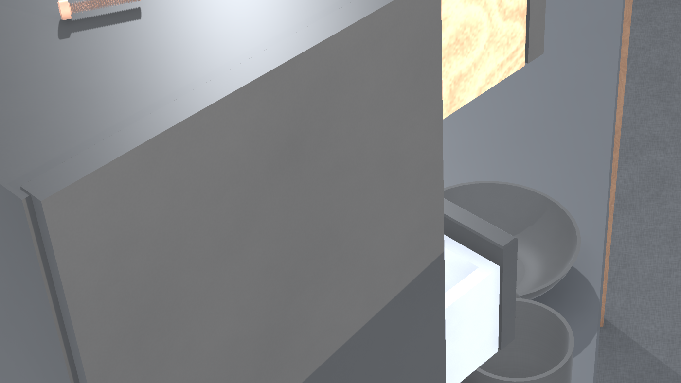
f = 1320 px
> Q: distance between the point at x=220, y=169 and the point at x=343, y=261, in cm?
10 cm.
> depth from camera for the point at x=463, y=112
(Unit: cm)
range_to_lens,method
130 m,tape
Roughly 127.3 cm. The 130 m figure must have the wrong number or unit.
